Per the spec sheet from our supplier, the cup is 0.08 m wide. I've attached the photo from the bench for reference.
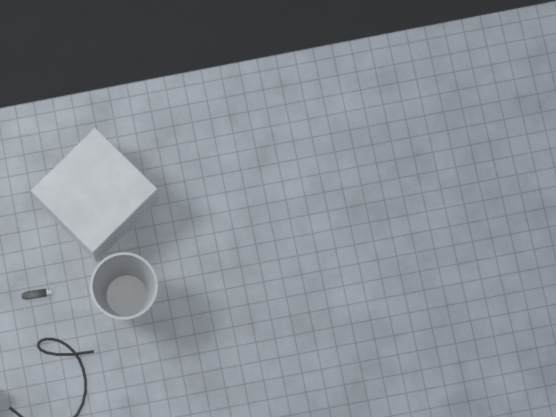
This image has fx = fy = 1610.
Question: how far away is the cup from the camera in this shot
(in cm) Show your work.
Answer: Real size = 8.0 cm (as stated)
Opposite edges: (90, 286), (157, 286)
Size in the image = 157 - 90 = 67 px
Distance from the camera = focal length * real size / size in the image = 1610 * 8.0 / 67 = 192.2 cm
